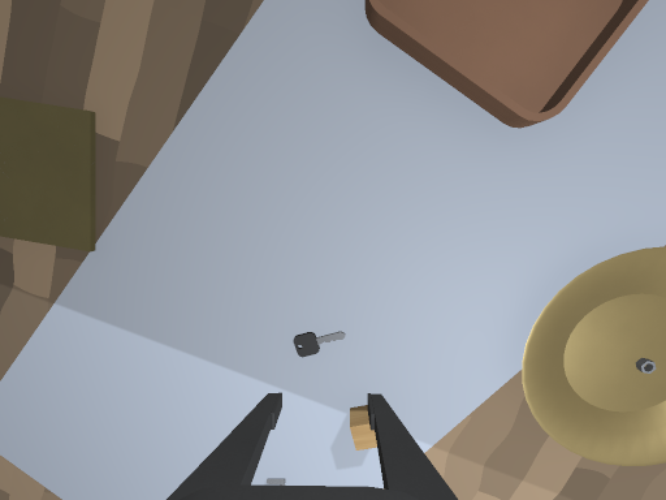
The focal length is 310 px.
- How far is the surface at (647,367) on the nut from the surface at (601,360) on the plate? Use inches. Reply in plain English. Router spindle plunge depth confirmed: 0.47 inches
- About 1.3 inches.
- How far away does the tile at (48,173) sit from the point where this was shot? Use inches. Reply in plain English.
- Estimated at 9.4 inches.
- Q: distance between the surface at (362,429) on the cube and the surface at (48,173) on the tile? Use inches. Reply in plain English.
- approx 12.3 inches
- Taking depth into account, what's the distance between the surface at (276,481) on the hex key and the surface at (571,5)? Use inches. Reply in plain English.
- approx 16.7 inches
